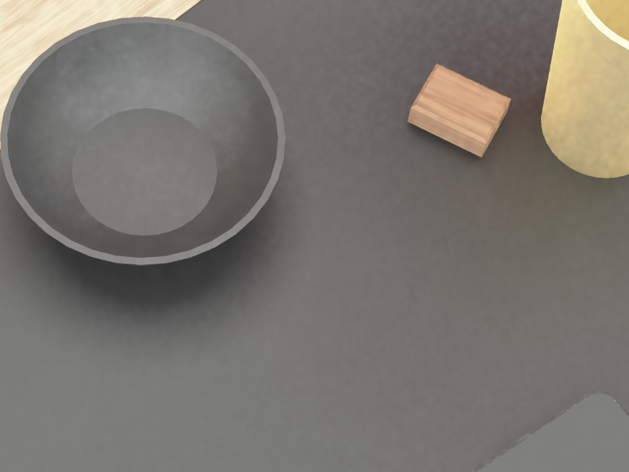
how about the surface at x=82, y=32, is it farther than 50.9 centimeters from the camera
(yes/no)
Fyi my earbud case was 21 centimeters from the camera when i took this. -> yes
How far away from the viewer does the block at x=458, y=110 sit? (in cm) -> Depth: 72.7 centimeters.
